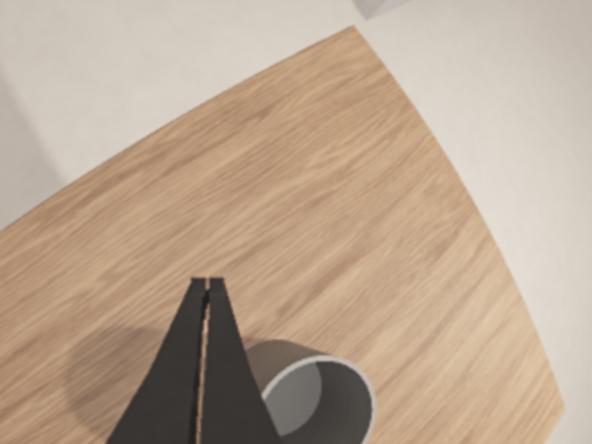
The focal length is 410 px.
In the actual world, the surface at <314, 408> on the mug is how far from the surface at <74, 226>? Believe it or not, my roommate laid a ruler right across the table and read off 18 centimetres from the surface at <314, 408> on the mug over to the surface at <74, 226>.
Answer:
18 centimetres
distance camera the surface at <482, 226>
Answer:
31.5 centimetres
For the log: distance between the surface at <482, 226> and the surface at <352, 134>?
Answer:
13.7 centimetres
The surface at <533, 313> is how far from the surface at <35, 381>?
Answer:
119.3 centimetres
